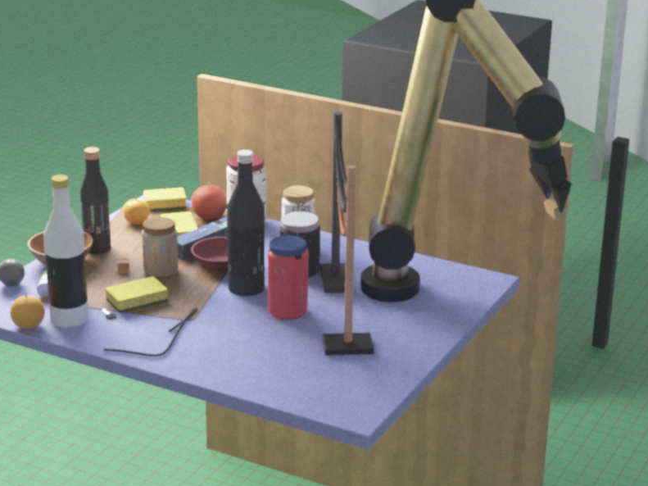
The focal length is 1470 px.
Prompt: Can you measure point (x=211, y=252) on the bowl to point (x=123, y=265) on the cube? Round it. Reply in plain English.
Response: The vector from point (x=211, y=252) on the bowl to point (x=123, y=265) on the cube has a length of 20cm.

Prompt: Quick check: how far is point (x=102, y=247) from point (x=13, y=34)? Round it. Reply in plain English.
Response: A straight line from point (x=102, y=247) to point (x=13, y=34) would be 462cm long.

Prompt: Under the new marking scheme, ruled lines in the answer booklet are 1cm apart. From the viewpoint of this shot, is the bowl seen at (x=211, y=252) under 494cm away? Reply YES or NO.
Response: YES.

